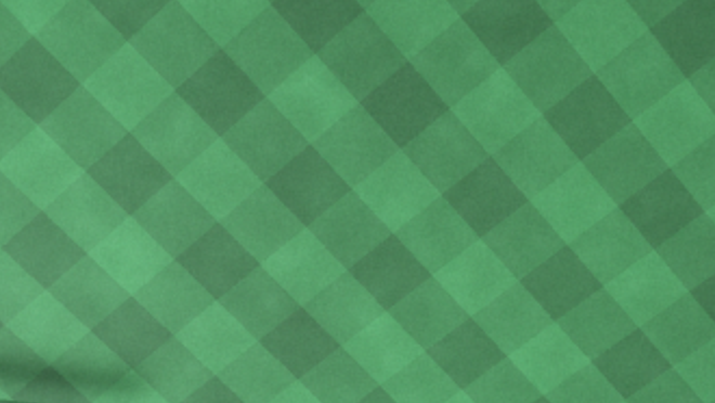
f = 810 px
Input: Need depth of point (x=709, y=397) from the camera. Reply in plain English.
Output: The range from the camera to point (x=709, y=397) is 22.6 centimetres.
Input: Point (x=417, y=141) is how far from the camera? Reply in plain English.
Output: Point (x=417, y=141) sits 20 centimetres from the camera.
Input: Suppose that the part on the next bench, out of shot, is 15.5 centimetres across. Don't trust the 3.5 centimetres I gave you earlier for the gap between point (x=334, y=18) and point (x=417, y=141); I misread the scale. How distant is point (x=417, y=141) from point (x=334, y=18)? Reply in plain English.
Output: Between point (x=334, y=18) and point (x=417, y=141), the distance is 3.7 centimetres.
